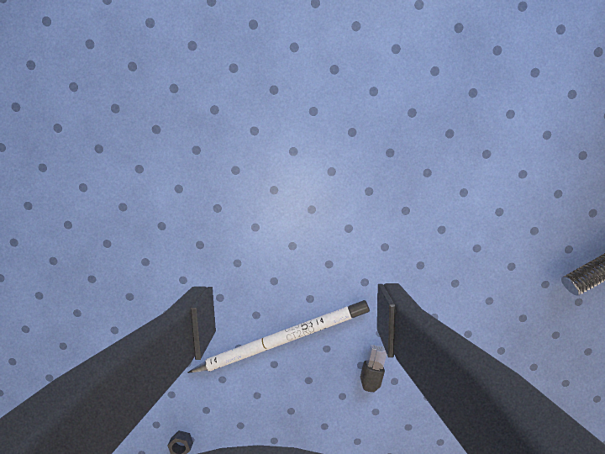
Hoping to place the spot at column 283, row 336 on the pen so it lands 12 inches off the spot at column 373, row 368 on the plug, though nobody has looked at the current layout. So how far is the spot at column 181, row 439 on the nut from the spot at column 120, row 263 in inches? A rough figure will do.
approx. 6 inches
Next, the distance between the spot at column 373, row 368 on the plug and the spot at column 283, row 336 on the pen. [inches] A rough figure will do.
approx. 3 inches
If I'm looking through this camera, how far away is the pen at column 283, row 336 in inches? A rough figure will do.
approx. 10 inches
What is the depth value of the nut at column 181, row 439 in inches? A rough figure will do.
approx. 11 inches
